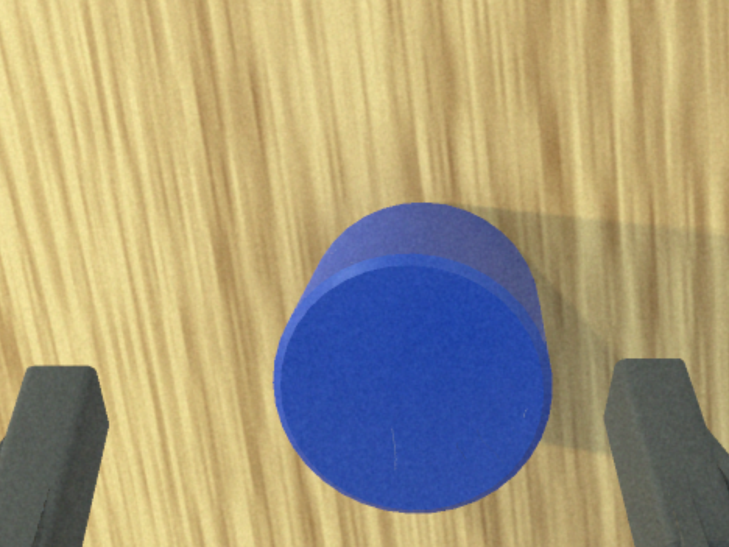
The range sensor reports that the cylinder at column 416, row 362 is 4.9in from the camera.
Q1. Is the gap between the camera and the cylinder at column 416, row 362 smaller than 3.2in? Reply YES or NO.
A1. NO

